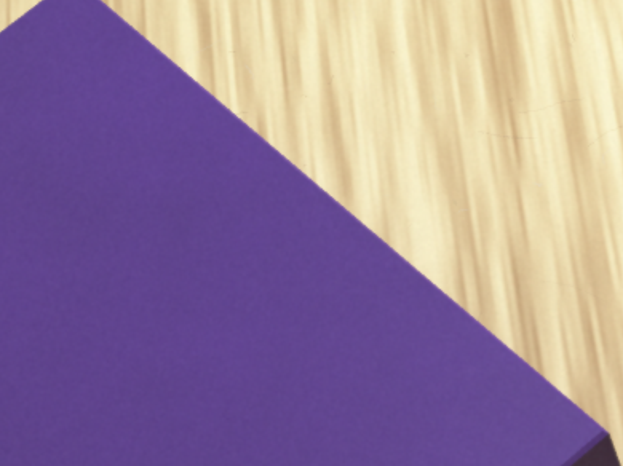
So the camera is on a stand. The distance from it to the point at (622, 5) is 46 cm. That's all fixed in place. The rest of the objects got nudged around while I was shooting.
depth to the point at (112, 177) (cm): 40
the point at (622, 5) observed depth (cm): 46
